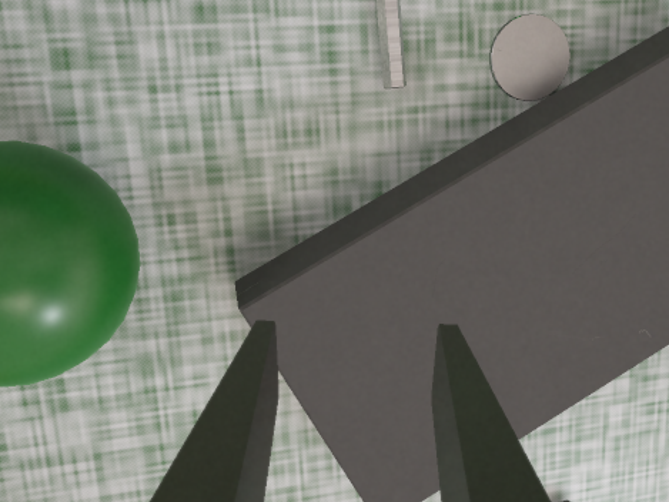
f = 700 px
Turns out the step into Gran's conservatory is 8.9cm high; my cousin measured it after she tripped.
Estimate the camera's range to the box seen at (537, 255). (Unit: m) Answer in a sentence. The camera depth at the box seen at (537, 255) is 0.193 m.
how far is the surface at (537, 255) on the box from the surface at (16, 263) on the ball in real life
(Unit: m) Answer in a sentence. The 3D distance between the surface at (16, 263) on the ball and the surface at (537, 255) on the box comes to 0.13 m.
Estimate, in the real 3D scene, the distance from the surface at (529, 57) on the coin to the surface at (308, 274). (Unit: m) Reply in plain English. Straight-line distance, the surface at (529, 57) on the coin to the surface at (308, 274): 0.093 m.
